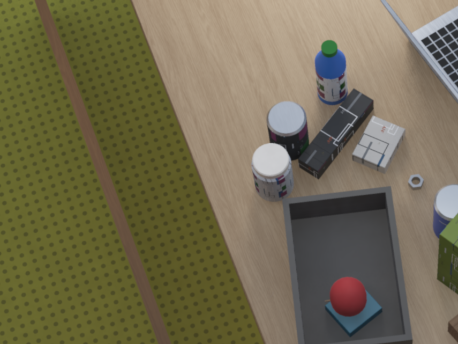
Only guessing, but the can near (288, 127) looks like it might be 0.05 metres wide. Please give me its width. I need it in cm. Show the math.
Depth ~ 304.6 cm
Edge pixels: (268, 133), (307, 128)
Size in the image = sqrt((307 - 268)**2 + (133 - 128)**2) = 39 px
Focal length ~ 1660 px
True size = depth * size in the image / focal length = 304.6 * 39 / 1660 = 7.2 cm
